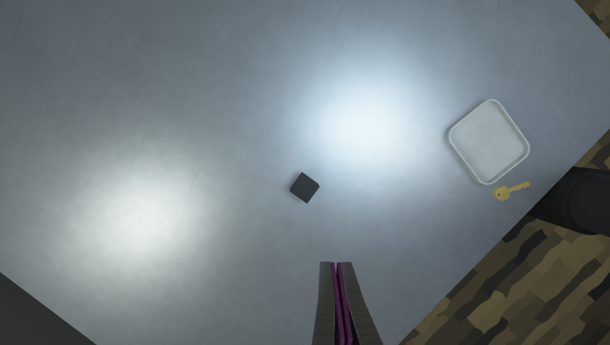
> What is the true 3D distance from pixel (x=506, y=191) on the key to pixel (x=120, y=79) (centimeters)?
Around 52.9 centimetres.
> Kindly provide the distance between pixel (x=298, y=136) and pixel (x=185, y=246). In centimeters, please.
Around 21.4 centimetres.
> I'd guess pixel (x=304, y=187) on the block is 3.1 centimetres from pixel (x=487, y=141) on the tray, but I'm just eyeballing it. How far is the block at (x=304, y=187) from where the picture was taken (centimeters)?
Around 39.2 centimetres.
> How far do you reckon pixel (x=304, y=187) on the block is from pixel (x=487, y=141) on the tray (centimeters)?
Around 25.3 centimetres.
